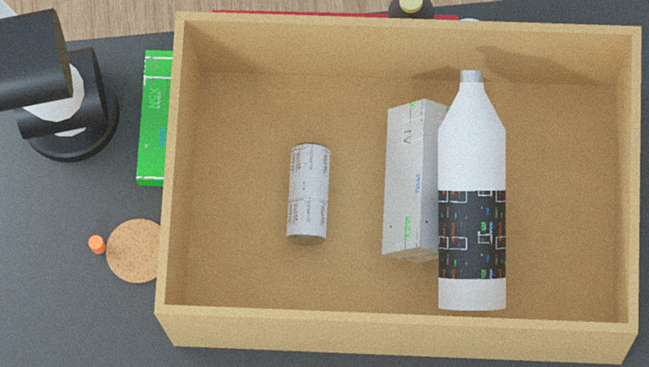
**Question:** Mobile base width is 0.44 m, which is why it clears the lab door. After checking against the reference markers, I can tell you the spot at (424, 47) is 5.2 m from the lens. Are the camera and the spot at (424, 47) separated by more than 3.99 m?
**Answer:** yep

